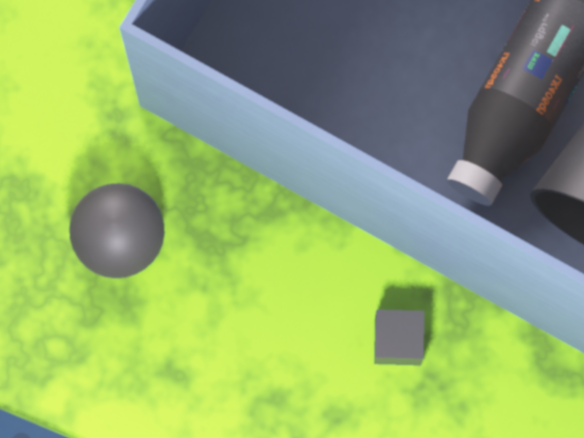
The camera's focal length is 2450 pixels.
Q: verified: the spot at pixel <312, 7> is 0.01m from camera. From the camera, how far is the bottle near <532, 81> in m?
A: 1.44m
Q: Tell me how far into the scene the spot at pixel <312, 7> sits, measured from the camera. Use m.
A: That 0.01m doesn't fit this picture. I'd estimate 1.5m.
